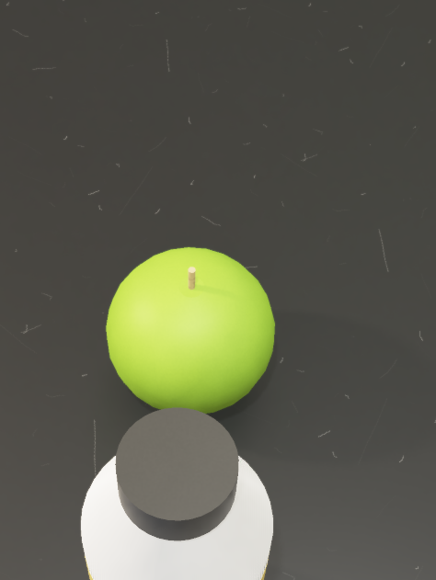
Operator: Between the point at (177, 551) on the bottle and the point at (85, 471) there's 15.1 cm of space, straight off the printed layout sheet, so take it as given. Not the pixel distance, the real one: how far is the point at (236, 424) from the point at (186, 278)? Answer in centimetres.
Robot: Approximately 7.8 cm.
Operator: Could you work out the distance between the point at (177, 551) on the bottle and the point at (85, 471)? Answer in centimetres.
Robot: 15.1 cm.
